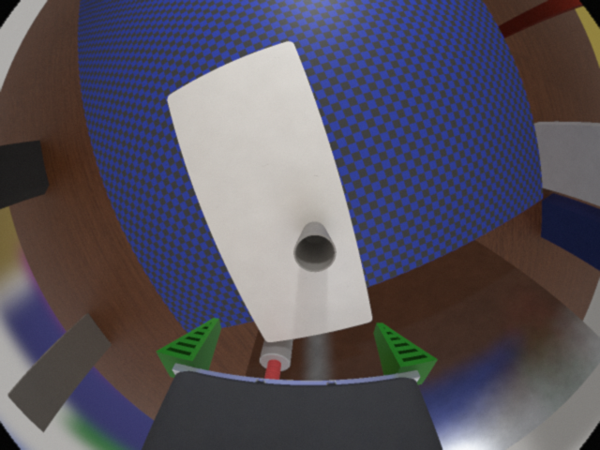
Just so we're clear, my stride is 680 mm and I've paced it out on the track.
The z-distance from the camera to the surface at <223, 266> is 489 mm.
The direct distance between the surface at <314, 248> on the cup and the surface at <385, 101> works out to 324 mm.
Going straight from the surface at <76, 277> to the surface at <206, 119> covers 2513 mm.
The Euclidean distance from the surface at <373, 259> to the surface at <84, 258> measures 2307 mm.
